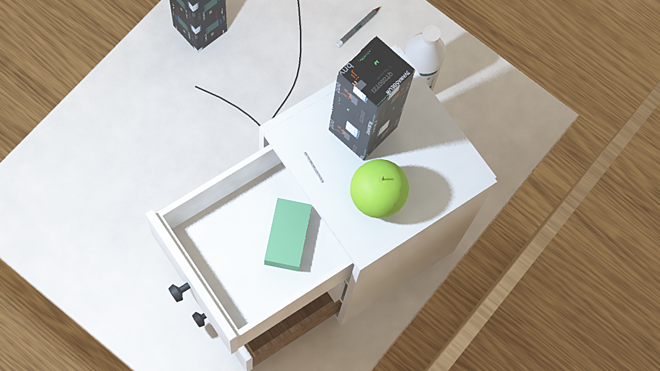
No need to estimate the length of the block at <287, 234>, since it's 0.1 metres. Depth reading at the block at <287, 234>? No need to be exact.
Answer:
The camera is 1.6 metres from the block at <287, 234>.
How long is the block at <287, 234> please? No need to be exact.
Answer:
0.1 metres, as you mentioned.
